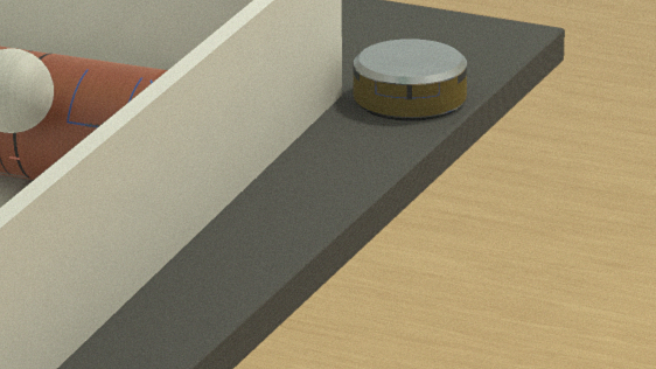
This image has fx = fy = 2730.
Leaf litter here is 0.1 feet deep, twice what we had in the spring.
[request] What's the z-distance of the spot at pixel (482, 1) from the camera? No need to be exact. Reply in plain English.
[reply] About 15 feet from the camera.
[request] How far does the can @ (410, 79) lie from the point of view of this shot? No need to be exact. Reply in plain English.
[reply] Approximately 7 feet.
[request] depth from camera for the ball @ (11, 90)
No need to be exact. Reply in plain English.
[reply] 6 feet or so.
